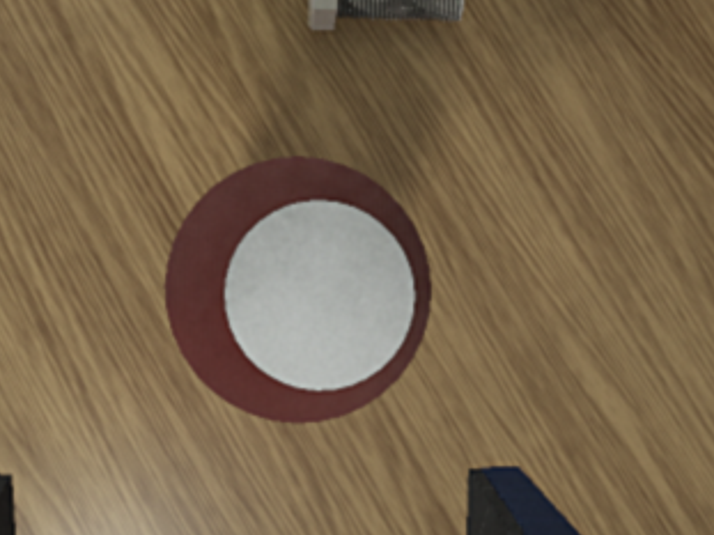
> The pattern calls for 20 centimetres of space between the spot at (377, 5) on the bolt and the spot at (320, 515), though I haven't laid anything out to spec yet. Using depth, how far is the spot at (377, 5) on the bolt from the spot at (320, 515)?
~20.4 centimetres
